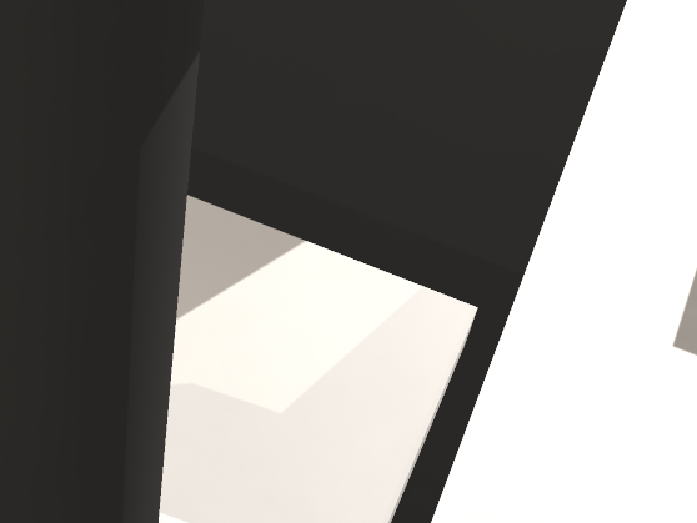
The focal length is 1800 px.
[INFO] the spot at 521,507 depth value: 1471 mm
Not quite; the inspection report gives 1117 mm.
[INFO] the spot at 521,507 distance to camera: 1117 mm
